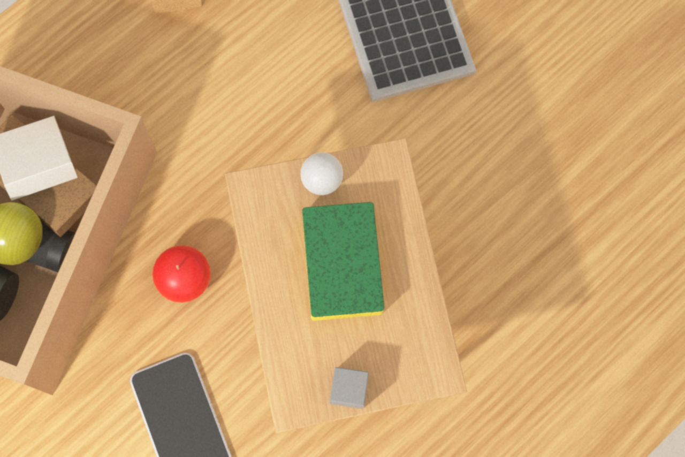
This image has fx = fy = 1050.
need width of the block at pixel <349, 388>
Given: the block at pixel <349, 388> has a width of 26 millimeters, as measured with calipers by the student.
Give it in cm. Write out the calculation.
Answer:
Physical size ≈ 2.6 cm (given)
There's nothing to calculate: the width is 2.6 cm.
